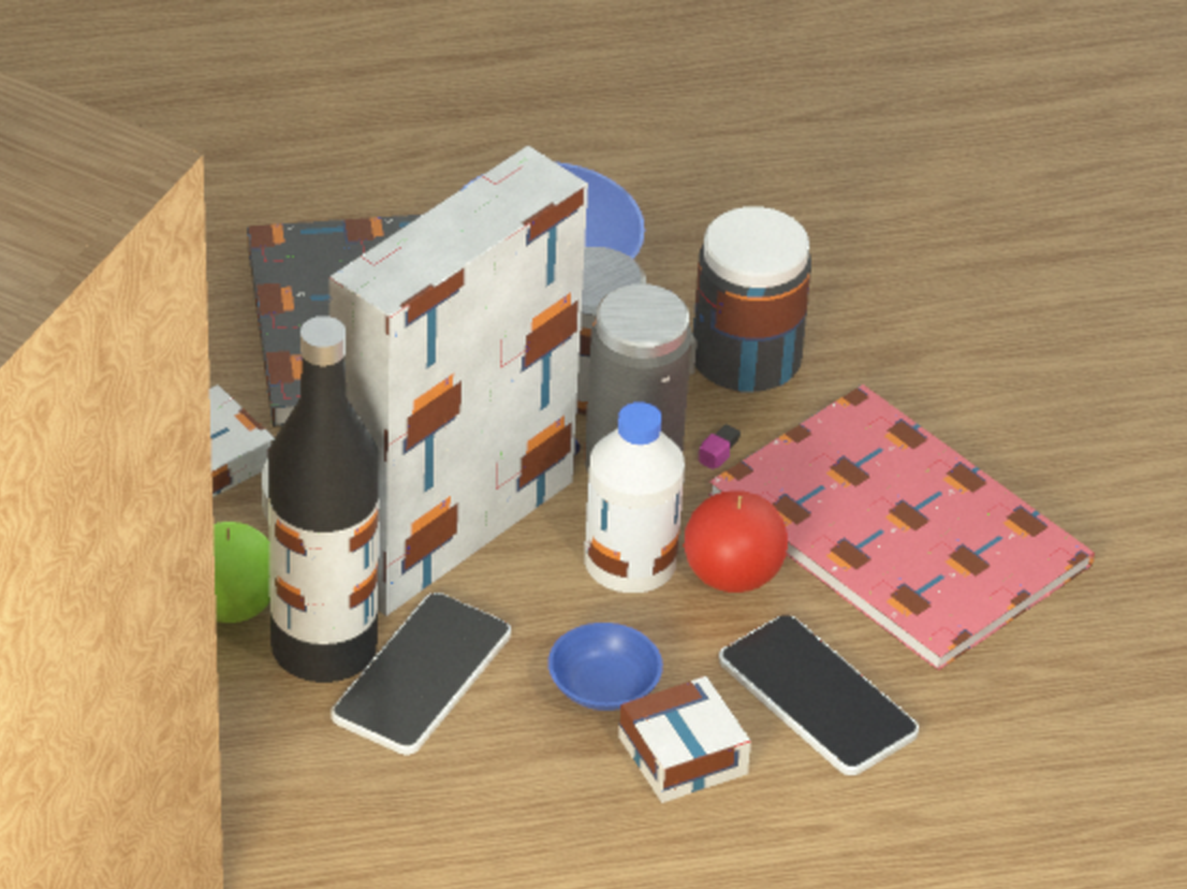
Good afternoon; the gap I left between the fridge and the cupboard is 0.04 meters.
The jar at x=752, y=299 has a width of 0.08 meters.
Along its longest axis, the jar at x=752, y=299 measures 0.14 meters.
